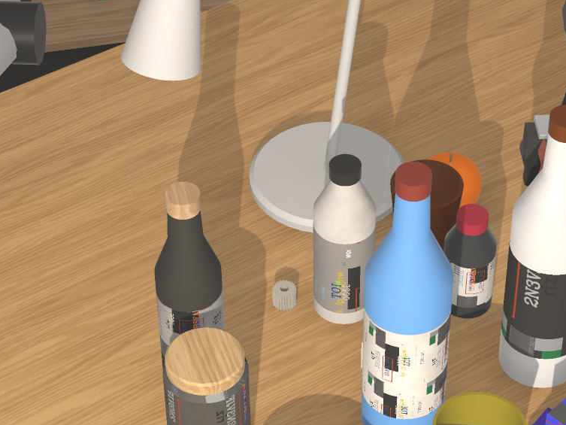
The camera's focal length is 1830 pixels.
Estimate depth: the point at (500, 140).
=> 197 cm.
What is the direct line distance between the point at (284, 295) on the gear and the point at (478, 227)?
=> 21 cm.
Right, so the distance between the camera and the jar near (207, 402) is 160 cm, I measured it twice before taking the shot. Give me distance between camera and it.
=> 160 cm.
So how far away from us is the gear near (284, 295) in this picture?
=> 182 cm.
